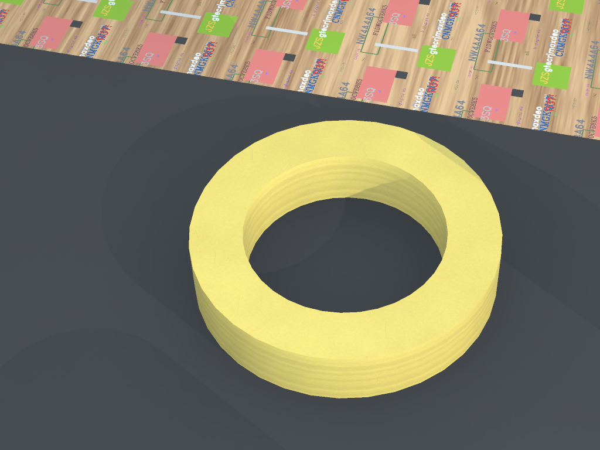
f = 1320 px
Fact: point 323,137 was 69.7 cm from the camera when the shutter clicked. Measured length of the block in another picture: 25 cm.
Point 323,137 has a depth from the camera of 69.7 cm.
